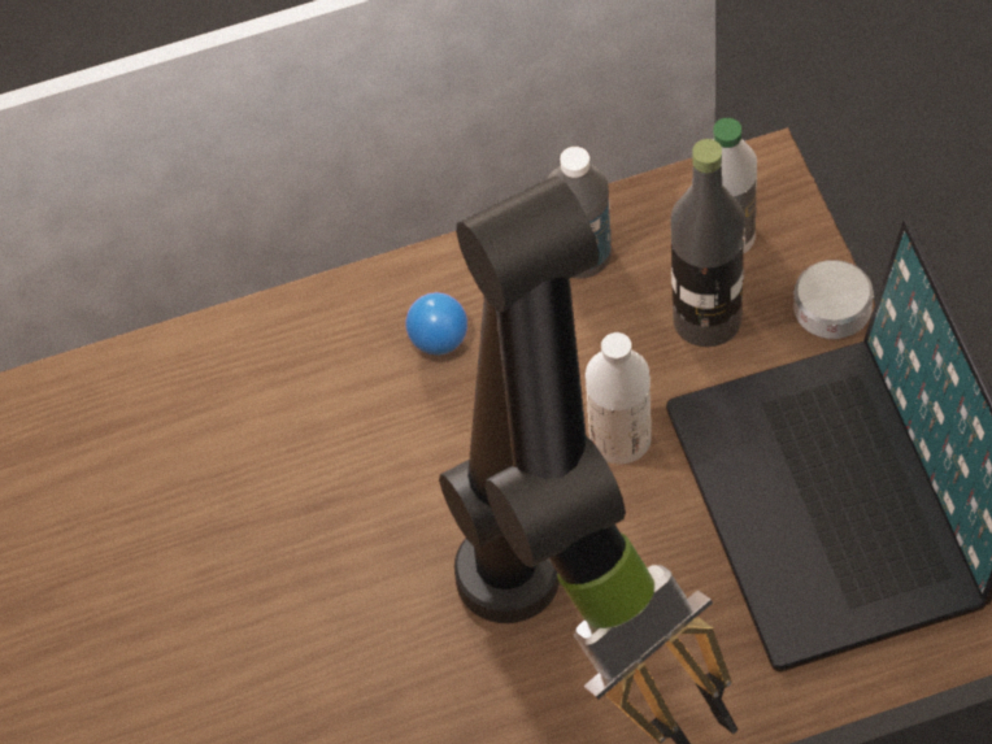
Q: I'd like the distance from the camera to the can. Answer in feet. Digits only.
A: 11.3
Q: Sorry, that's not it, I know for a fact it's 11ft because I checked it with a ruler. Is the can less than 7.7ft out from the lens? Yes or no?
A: no
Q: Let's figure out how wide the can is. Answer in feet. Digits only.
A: 0.3
